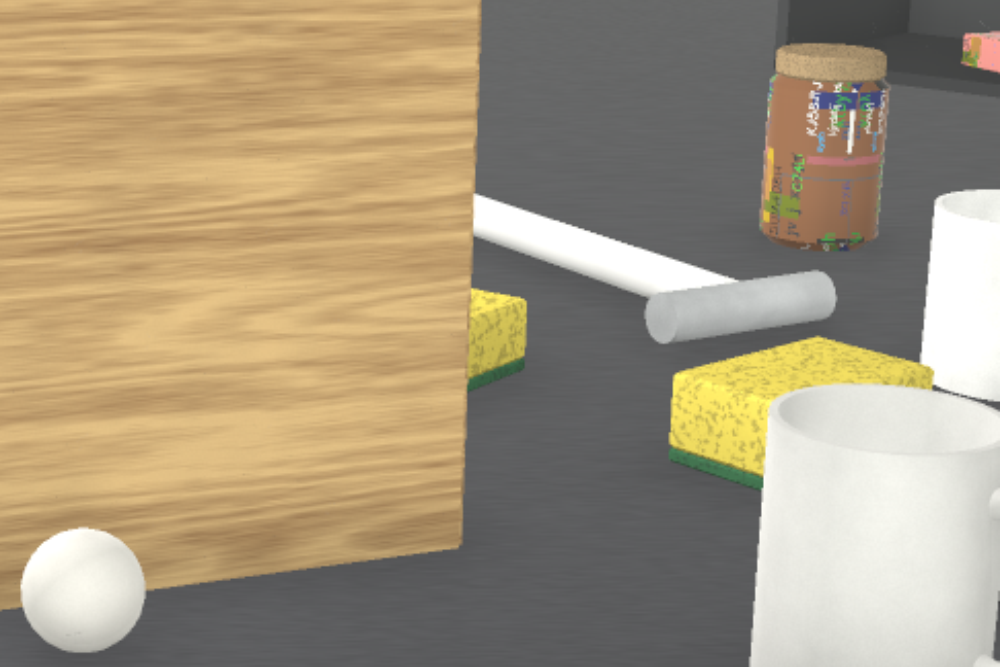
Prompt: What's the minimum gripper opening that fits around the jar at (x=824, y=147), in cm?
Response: Approximately 7.2 centimetres.

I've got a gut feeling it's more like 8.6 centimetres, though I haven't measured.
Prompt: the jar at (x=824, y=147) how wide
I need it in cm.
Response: 7.2 centimetres

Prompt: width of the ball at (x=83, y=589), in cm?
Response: Approximately 4.2 centimetres.

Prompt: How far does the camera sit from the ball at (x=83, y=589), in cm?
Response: About 77.9 centimetres from the camera.

